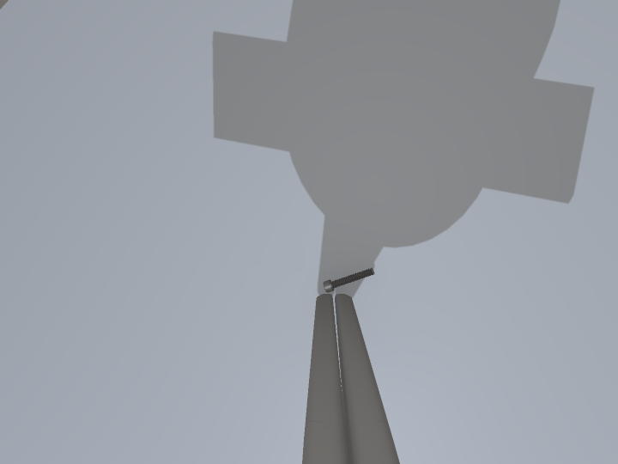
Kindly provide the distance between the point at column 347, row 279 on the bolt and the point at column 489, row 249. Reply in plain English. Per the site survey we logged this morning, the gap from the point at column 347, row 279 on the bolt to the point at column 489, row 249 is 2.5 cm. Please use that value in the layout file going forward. Taking depth into account, the point at column 347, row 279 on the bolt and the point at column 489, row 249 are 2.5 cm apart.
